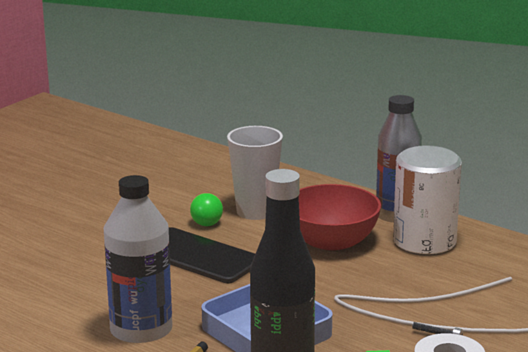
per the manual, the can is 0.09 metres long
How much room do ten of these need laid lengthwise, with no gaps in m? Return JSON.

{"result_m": 0.9}

